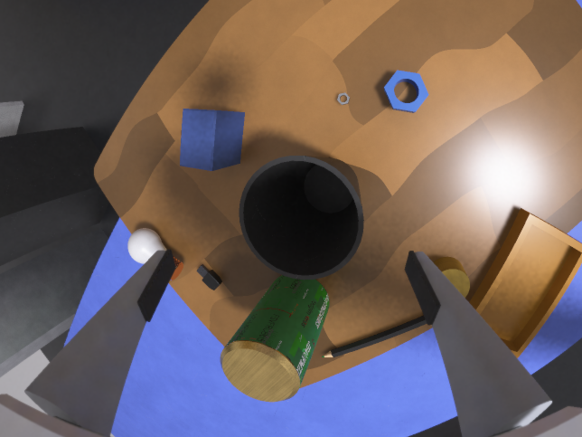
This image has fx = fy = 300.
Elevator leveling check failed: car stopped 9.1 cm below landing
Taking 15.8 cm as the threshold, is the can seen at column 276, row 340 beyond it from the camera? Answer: yes
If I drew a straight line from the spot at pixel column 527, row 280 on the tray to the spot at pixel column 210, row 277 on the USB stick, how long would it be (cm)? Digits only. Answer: 34.4
